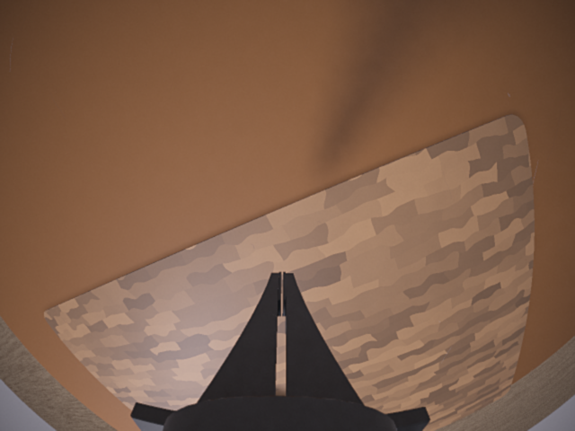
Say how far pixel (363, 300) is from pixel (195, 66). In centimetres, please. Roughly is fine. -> 20 centimeters
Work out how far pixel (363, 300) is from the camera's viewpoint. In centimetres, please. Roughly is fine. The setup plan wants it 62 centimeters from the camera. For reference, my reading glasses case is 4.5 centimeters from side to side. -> 20 centimeters
